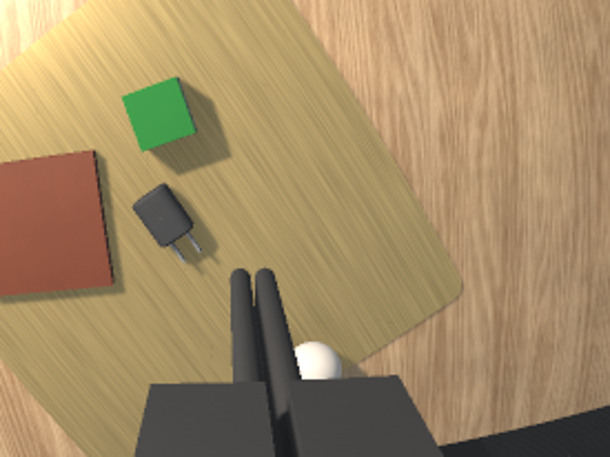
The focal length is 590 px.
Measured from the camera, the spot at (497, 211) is 42 centimetres away.
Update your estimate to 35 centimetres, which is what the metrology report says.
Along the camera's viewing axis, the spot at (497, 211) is 35 centimetres out.
